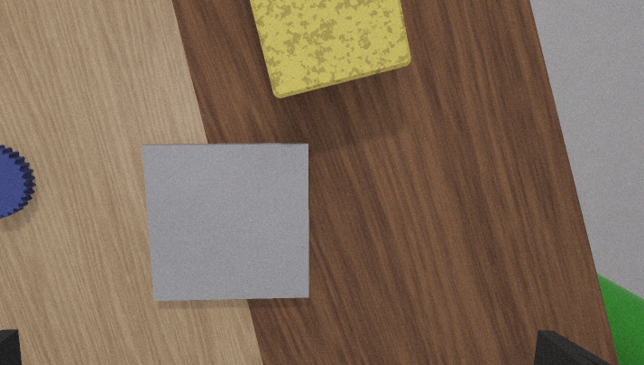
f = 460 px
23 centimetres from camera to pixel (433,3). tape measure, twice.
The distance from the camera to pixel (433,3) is 23 centimetres.
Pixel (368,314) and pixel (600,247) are 99.6 centimetres apart.
